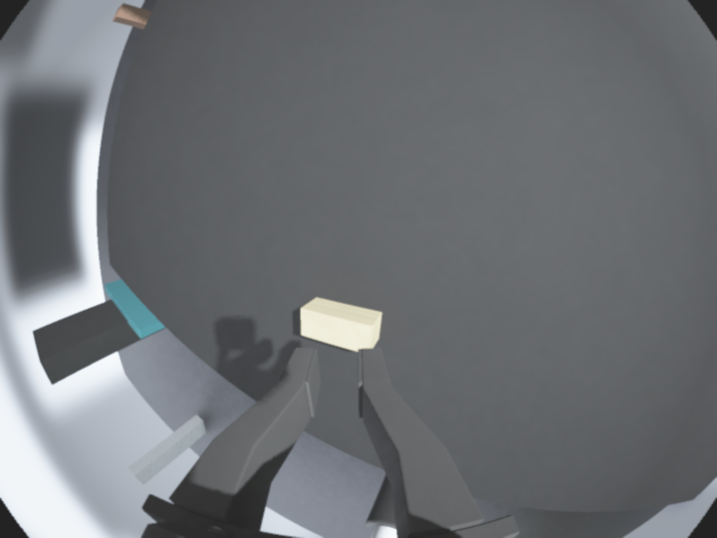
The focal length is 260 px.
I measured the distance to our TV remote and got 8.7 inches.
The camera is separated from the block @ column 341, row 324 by 8.6 inches.
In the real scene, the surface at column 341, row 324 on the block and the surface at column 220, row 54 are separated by 14.3 inches, point to point.
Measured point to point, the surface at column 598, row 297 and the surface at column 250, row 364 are 15.9 inches apart.
